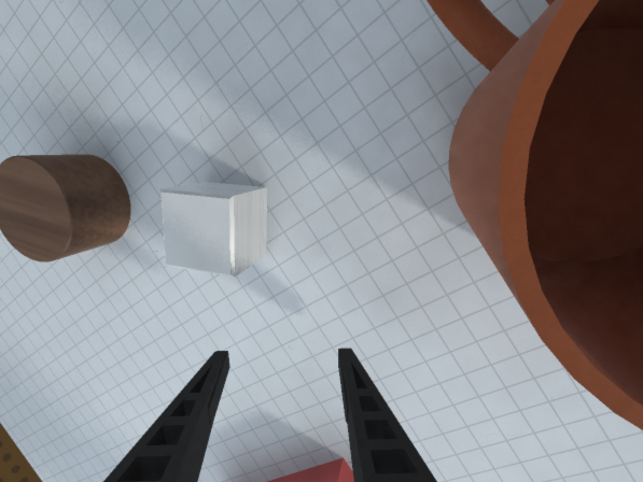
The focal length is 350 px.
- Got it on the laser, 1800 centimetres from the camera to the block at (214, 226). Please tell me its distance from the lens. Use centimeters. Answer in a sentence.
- That 1800 centimetres doesn't fit this picture. I'd estimate 12.5 centimetres.
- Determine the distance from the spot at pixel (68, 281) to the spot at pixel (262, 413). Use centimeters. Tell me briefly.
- Looks like 13.4 centimetres.
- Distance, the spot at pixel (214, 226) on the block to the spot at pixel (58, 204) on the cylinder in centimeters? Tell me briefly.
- 7.3 centimetres or so.
